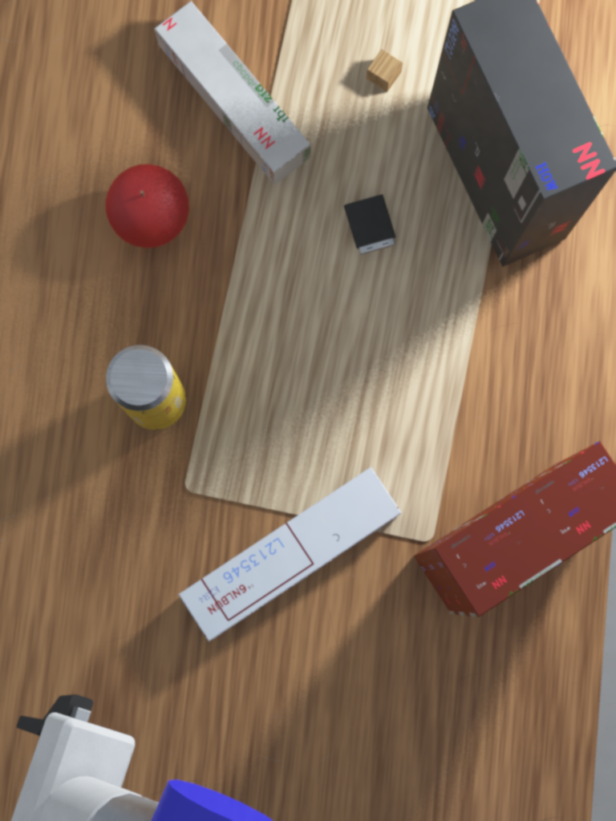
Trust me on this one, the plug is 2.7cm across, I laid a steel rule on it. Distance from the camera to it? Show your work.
Actual size ~ 2.7 cm, as given
Edge pixels: (351, 230), (390, 218)
Apparent size = sqrt((390 - 351)**2 + (230 - 218)**2) = 41 px
Focal length ~ 1400 px
Depth = focal length * actual size / apparent size = 1400 * 2.7 / 41 = 92.2 cm
